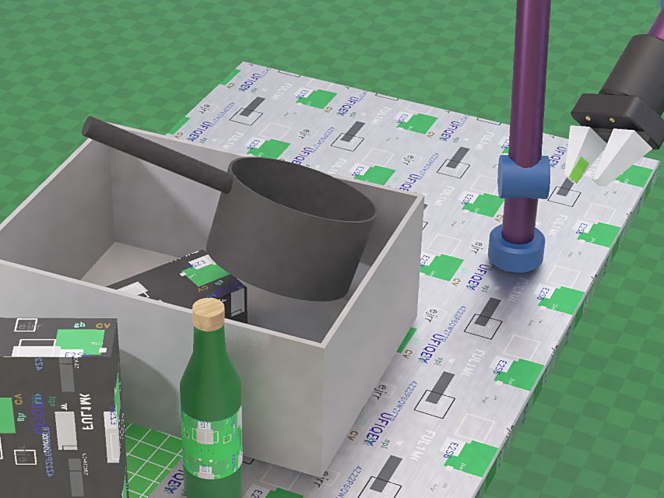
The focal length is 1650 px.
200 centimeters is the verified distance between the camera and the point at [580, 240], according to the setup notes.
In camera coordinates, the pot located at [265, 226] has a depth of 166 centimeters.
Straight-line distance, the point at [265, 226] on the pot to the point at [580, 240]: 50 centimeters.
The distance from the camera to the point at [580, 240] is 200 centimeters.
